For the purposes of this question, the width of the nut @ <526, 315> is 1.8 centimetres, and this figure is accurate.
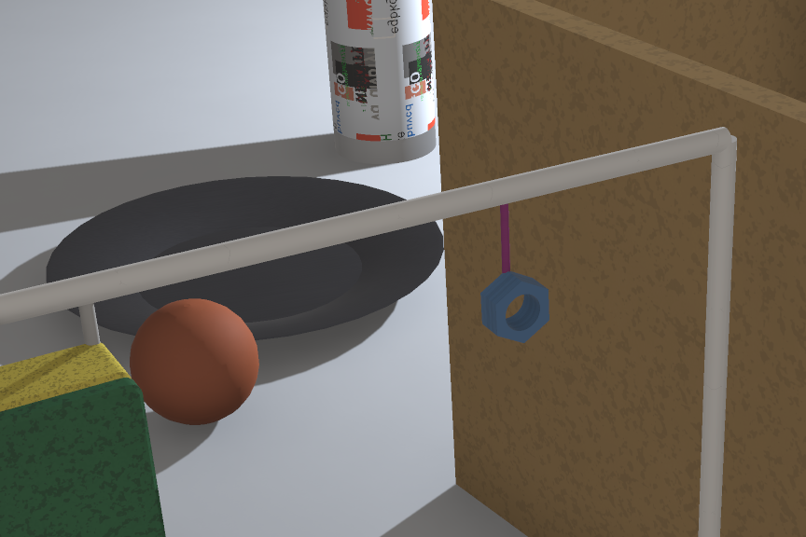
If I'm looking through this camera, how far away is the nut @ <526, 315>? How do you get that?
Actual span ≈ 1.8 cm (from the question)
Edge pixels: (490, 330), (539, 282)
Span in the image = √((539 − 490)² + (330 − 282)²) = 69 px
Focal length ≈ 1710 px
Distance from the camera = focal length × actual span / span in the image = 1710 × 1.8 / 69 = 44.6 cm
